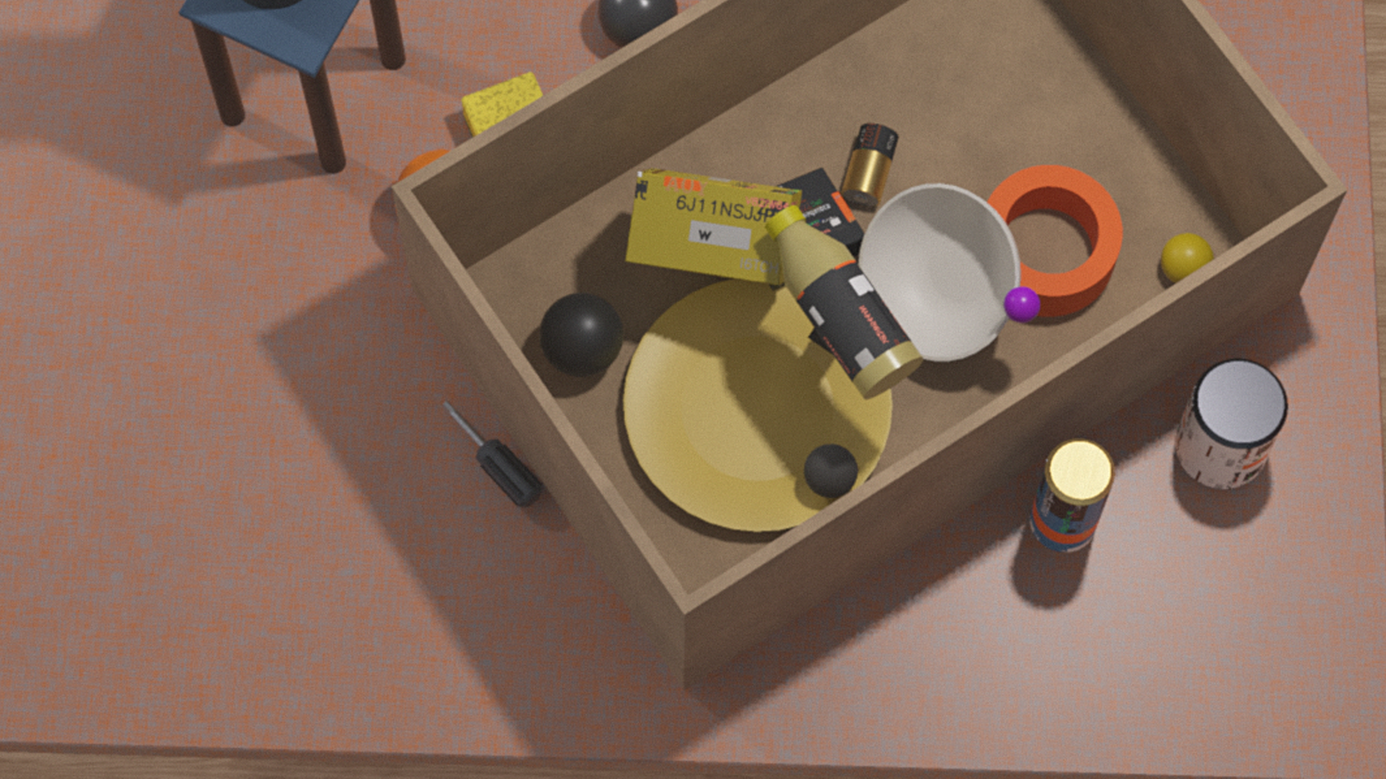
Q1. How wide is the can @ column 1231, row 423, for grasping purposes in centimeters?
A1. 7 cm.

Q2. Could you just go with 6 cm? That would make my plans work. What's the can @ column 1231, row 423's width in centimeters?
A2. 7 cm.

